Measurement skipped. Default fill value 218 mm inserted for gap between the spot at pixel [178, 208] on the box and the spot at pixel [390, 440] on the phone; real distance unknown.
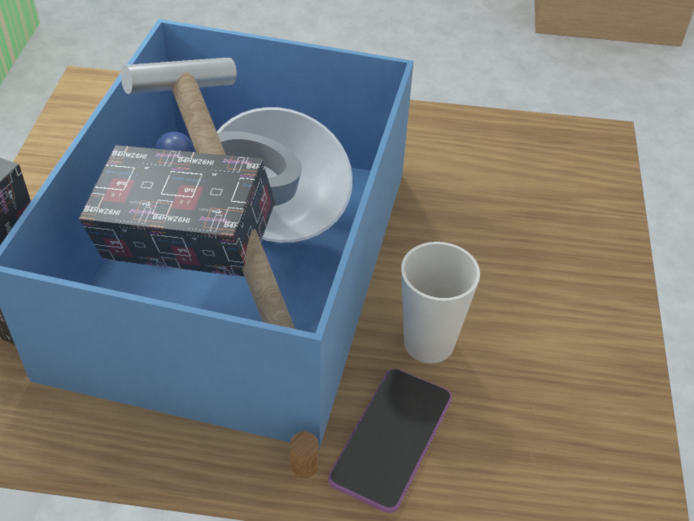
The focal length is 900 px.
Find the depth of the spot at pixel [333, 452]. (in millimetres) Its depth is about 856 mm.
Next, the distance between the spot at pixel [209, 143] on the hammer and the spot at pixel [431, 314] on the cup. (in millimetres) Somewhere around 264 mm.
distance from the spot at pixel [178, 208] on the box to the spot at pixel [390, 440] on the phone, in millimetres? roughly 295 mm
